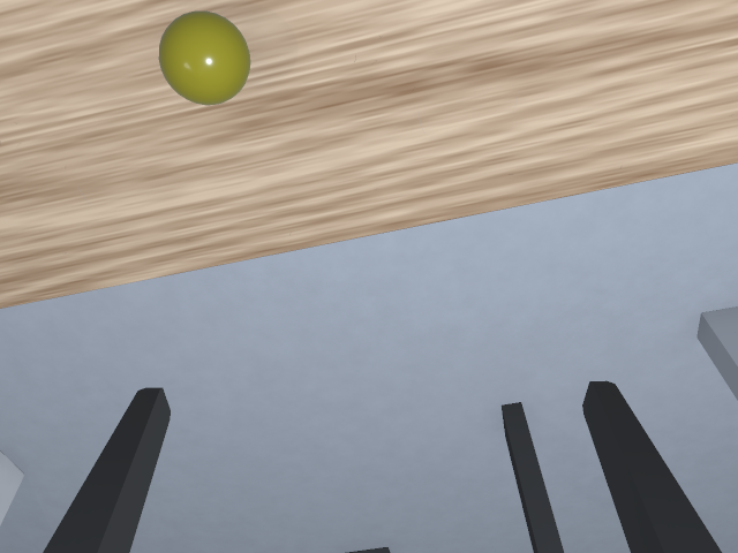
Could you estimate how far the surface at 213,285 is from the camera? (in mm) 1357 millimetres
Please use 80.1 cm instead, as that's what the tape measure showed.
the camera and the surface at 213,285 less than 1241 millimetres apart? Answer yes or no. Yes
